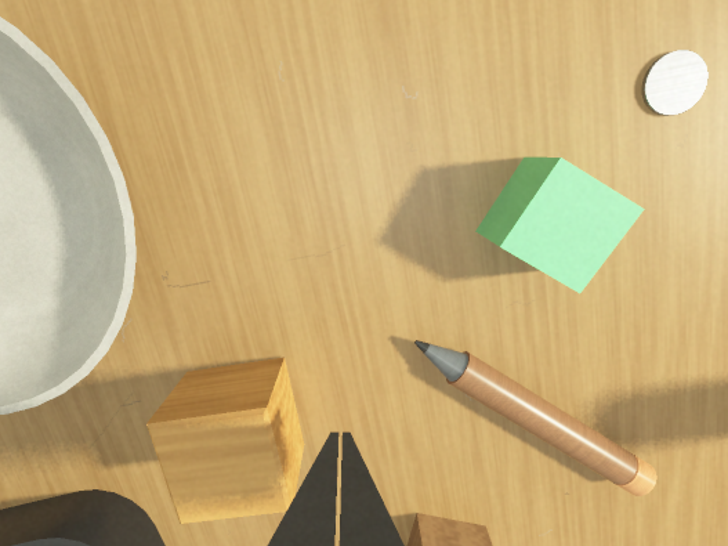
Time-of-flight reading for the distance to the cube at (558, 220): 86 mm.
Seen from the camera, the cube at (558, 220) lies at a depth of 86 mm.
